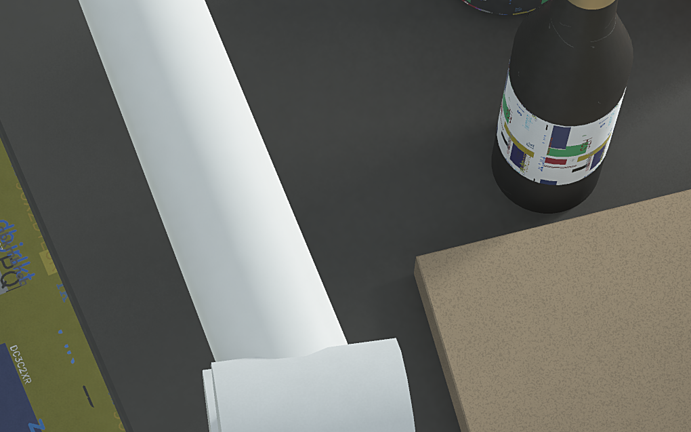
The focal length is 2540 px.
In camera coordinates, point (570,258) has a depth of 133.8 centimeters.
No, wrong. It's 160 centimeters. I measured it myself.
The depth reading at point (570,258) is 160 centimeters.
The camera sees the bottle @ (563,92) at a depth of 148.5 centimeters.
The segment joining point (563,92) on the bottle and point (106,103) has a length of 33.8 centimeters.
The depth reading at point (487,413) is 156 centimeters.
